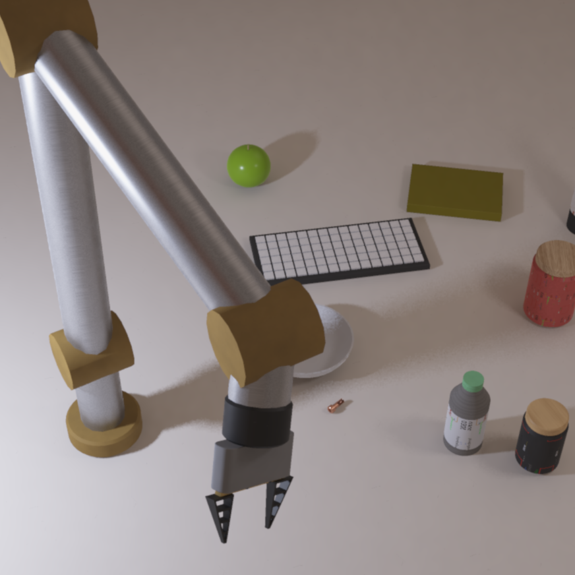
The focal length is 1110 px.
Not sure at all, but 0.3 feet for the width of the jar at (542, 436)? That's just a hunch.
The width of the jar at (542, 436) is 0.2 feet.
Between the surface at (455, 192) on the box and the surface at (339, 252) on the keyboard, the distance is 0.9 feet.
